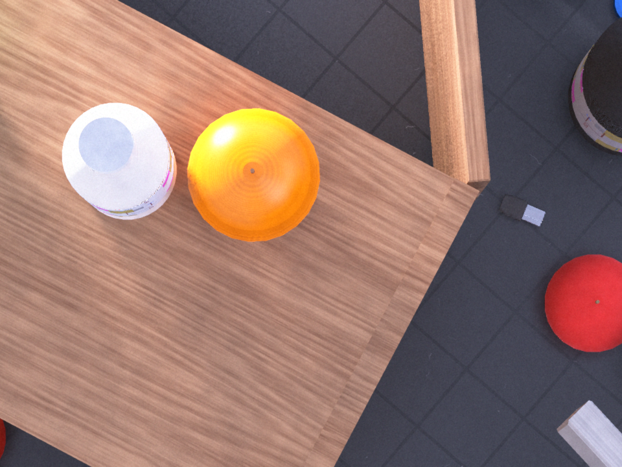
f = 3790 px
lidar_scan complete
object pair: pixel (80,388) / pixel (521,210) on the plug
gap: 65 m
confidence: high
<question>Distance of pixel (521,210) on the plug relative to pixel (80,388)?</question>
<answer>I think there's been a mix-up: it looks like 65 centimeters, not 65 m.</answer>
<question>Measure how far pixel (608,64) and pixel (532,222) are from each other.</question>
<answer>27 centimeters</answer>
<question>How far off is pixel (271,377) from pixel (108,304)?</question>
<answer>11 centimeters</answer>
